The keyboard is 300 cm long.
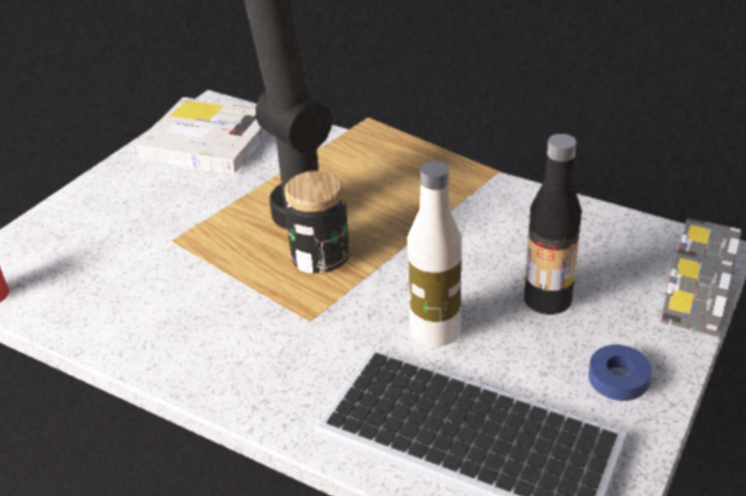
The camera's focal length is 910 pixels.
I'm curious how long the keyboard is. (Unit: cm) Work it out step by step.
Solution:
300 cm can't be right, so I'll go by the picture.
Distance ≈ 93.2 cm
Edge pixels: (341, 391), (609, 486)
Size in pixels = √((609 − 341)² + (486 − 391)²) = 284 px
True size = distance × size in pixels ÷ focal length = 93.2 × 284 ÷ 910 = 29.1 cm
